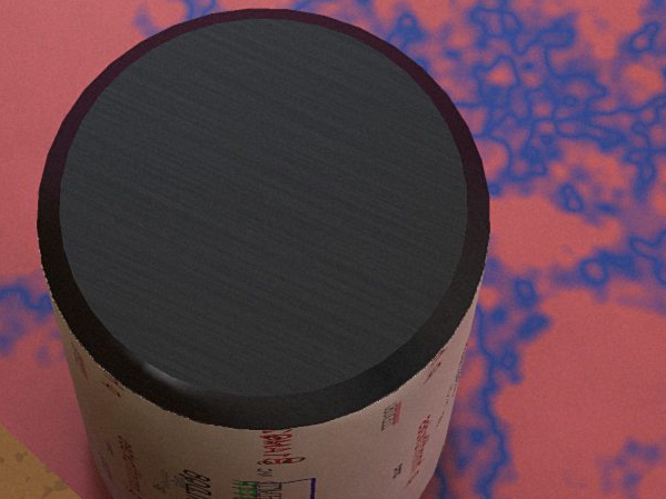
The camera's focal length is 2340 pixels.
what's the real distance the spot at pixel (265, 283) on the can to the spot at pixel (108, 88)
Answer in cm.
The segment joining the spot at pixel (265, 283) on the can and the spot at pixel (108, 88) has a length of 4.3 cm.
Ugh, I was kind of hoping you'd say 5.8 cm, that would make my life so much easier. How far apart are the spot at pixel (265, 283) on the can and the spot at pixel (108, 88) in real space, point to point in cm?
Straight-line distance, the spot at pixel (265, 283) on the can to the spot at pixel (108, 88): 4.3 cm.
